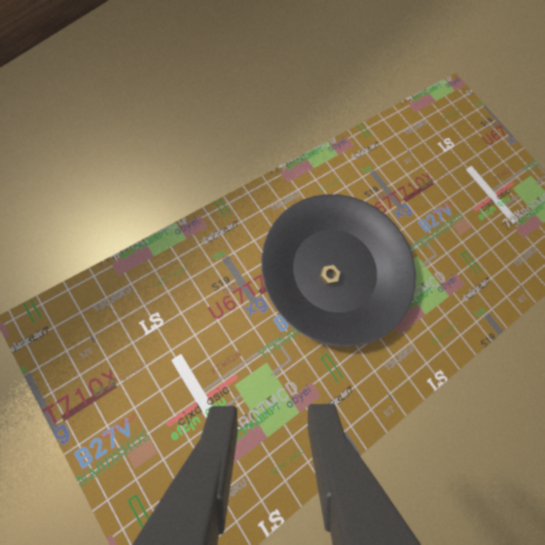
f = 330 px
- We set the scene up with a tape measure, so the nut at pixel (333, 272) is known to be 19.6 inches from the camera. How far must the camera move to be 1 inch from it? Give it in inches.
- That comes to 18.6 inches.
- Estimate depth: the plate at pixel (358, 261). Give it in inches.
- The camera depth at the plate at pixel (358, 261) is 20.2 inches.
